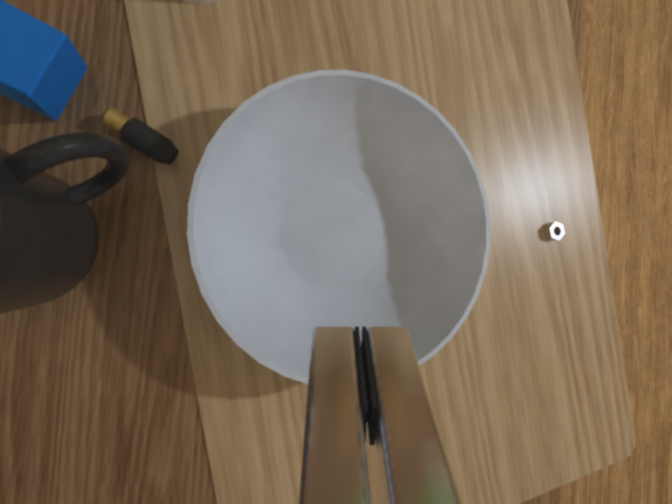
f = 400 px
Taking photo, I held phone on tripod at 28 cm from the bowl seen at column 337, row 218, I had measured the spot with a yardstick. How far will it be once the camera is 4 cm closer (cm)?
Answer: 24
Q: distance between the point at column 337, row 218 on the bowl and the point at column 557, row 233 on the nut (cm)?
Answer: 19.1
